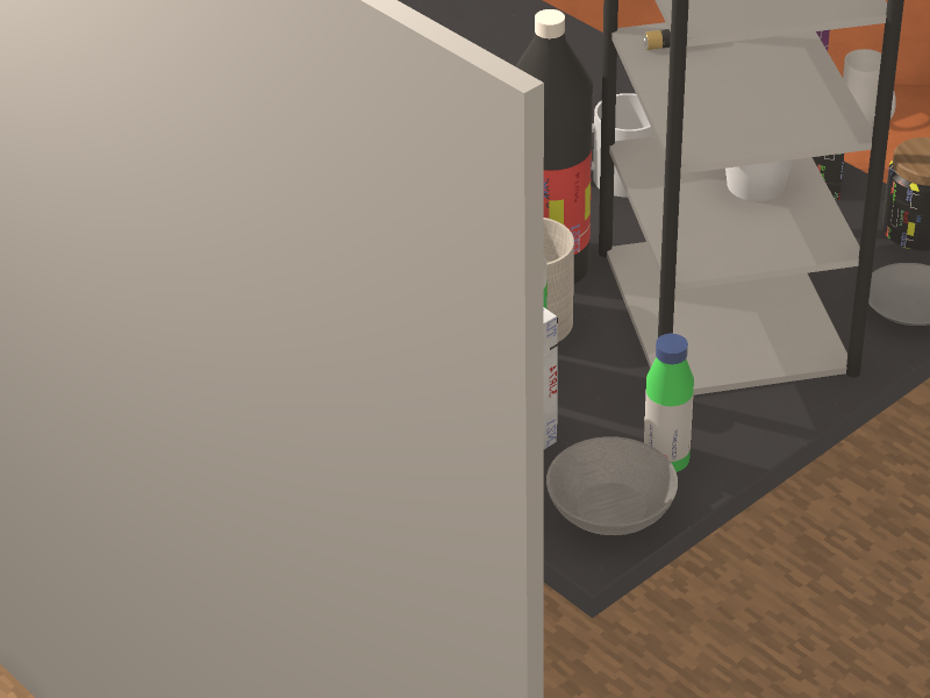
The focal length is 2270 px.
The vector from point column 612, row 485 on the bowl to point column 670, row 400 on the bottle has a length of 0.11 metres.
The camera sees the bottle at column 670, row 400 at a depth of 2.14 metres.
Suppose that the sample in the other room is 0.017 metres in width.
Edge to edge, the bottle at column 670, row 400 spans 0.04 metres.
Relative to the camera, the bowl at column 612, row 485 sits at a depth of 2.18 metres.
